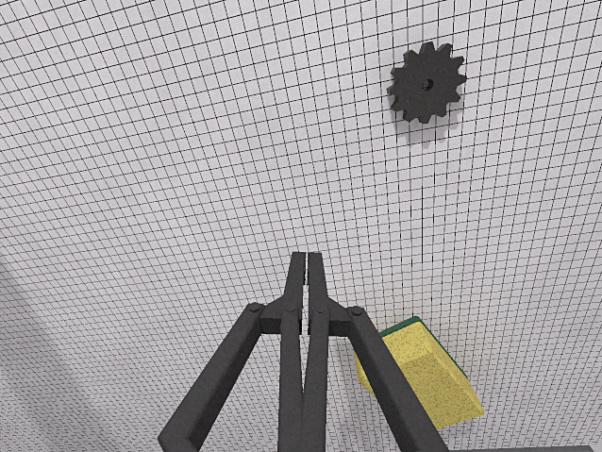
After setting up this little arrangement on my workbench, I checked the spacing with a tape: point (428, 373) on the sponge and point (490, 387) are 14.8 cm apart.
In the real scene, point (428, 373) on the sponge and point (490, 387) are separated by 14.8 cm, point to point.
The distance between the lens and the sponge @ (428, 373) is 28 cm.
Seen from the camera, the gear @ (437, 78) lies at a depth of 18.9 cm.
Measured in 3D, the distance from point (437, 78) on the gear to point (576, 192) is 15.9 cm.
